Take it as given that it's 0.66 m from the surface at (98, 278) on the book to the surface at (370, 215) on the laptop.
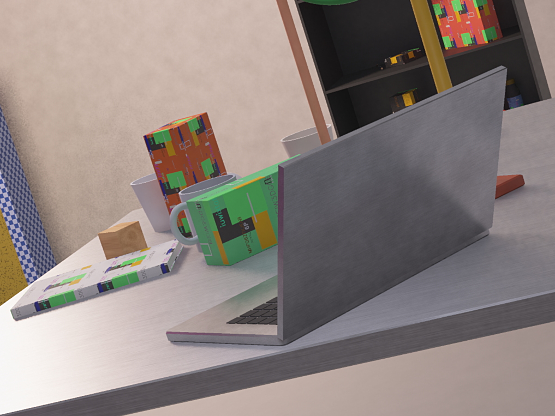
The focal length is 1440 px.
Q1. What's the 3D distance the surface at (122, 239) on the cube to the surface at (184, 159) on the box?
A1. Straight line: 0.15 m.

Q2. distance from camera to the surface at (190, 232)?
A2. 2.13 m from the camera.

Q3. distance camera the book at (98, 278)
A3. The depth is 1.97 m.

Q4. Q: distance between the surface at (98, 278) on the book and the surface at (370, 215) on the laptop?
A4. 0.66 m

